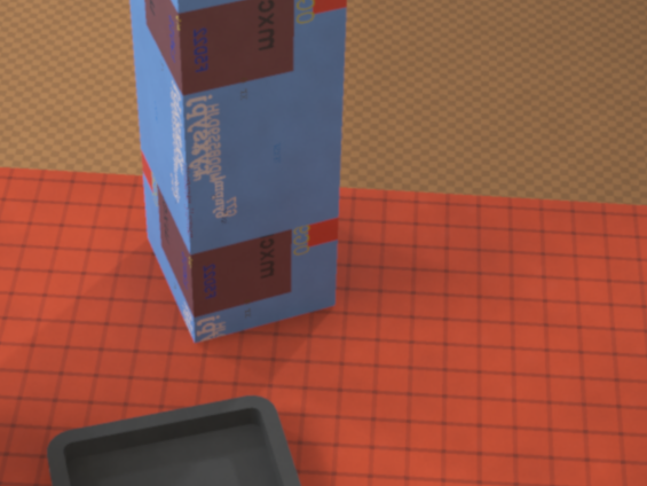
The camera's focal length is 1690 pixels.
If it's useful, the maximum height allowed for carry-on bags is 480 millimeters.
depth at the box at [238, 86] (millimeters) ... 686
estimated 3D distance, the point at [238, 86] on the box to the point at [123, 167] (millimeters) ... 1280
